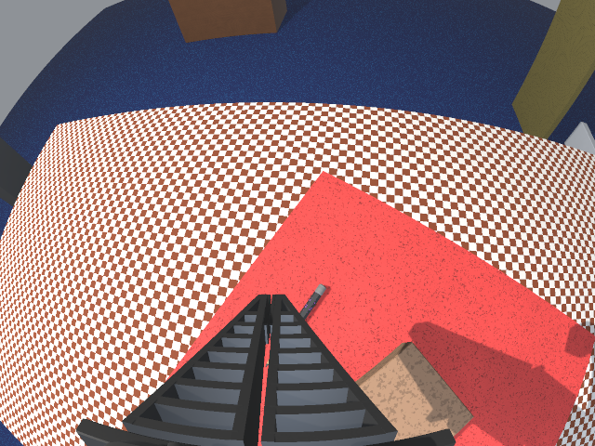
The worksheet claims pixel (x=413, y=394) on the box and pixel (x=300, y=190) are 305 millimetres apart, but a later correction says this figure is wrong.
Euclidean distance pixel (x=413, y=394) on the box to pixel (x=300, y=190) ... 233 millimetres.
